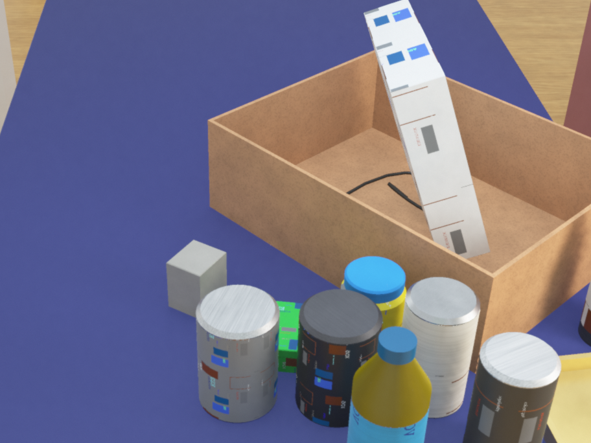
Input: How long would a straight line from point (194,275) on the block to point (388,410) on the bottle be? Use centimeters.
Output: 29.7
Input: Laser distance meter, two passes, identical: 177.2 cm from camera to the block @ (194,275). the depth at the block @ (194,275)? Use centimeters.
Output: 177.2
